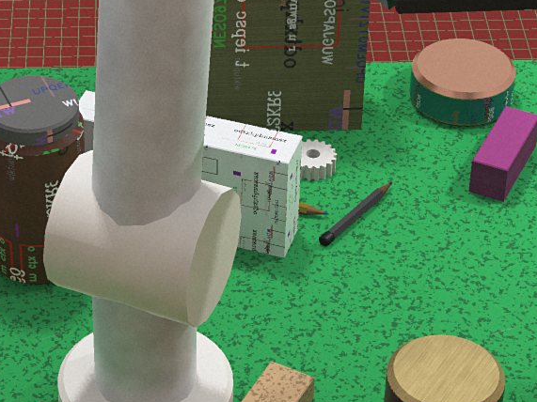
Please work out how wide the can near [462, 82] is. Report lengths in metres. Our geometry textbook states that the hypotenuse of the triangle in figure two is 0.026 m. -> Around 0.08 m
